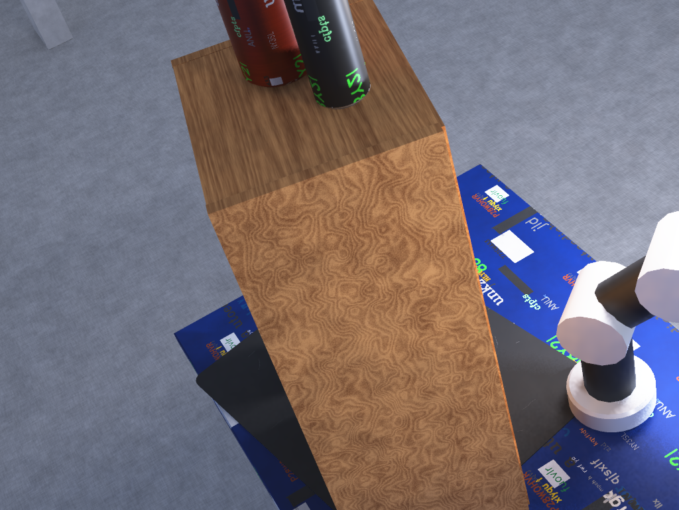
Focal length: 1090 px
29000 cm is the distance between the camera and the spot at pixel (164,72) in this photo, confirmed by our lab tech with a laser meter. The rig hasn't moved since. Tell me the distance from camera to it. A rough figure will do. It looks closer to 368 cm, so I'd double-check that 29000 cm.
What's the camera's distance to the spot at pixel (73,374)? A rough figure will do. Approximately 273 cm.
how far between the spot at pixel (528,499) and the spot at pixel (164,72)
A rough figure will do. I get 266 cm.
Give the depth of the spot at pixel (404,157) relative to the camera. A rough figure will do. The camera is 94 cm from the spot at pixel (404,157).
